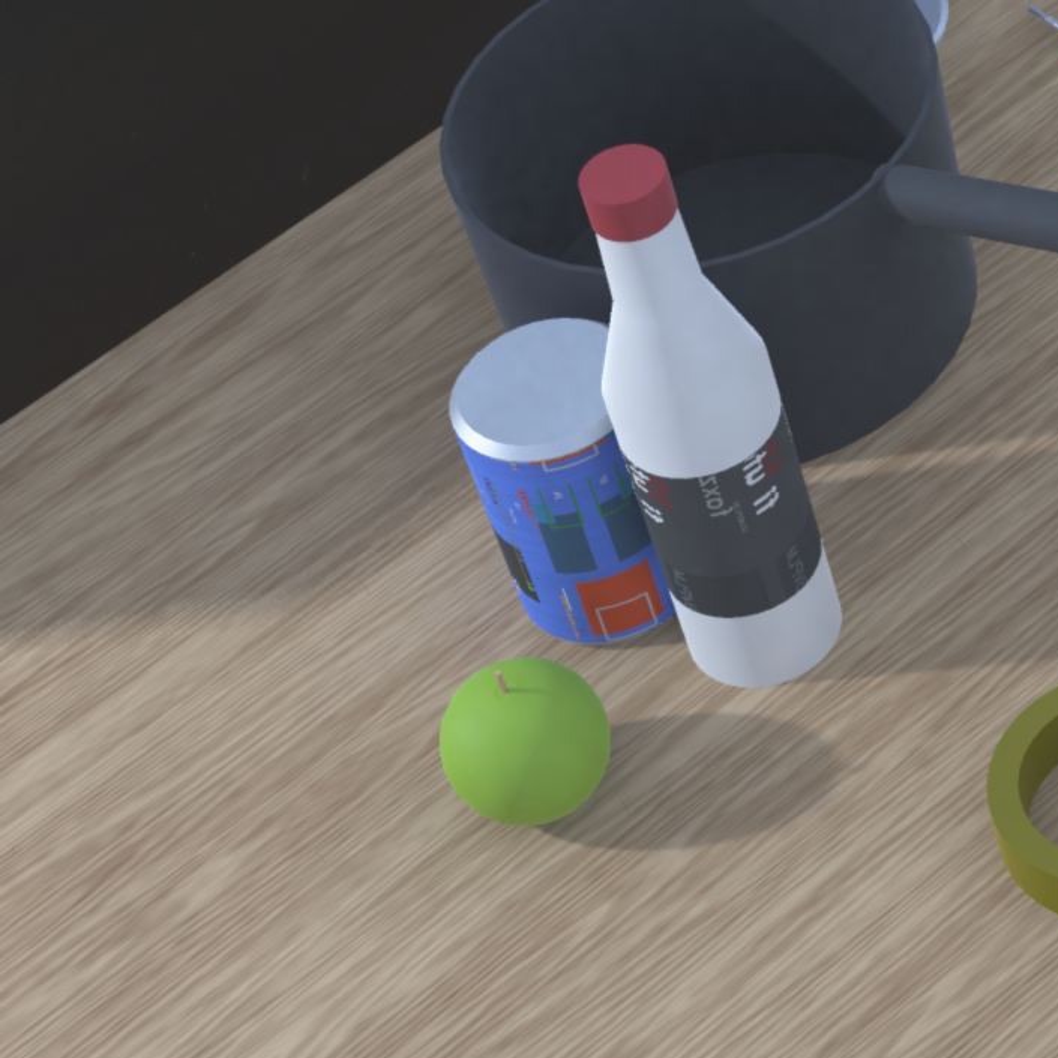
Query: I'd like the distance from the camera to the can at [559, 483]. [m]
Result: About 1.27 meters
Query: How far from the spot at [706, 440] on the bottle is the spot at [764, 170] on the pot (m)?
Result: About 0.32 meters
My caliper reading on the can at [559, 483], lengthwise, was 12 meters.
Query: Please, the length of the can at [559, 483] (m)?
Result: It looks closer to 0.12 meters, so I'd double-check that 12 meters.
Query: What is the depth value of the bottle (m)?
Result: About 1.21 meters
